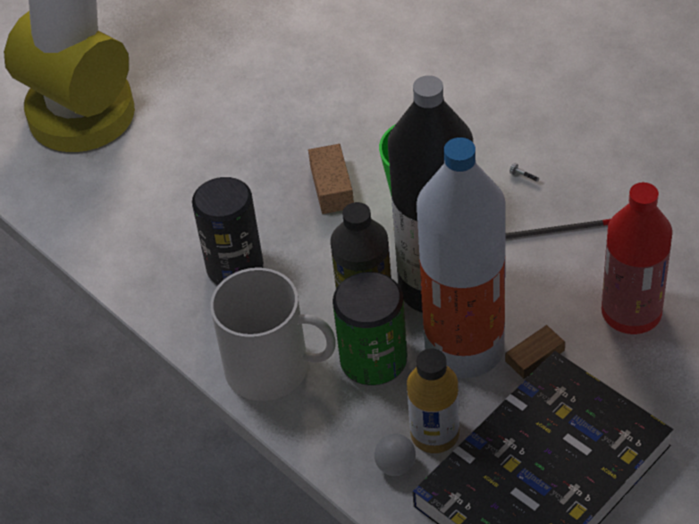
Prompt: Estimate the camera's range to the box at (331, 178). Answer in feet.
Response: 6.1 feet

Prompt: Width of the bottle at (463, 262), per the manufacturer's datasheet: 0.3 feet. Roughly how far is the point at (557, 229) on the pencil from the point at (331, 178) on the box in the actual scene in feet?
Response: 1 foot

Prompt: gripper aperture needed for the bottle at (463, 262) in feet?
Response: 0.3 feet

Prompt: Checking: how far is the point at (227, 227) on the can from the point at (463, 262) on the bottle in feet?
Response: 1.1 feet

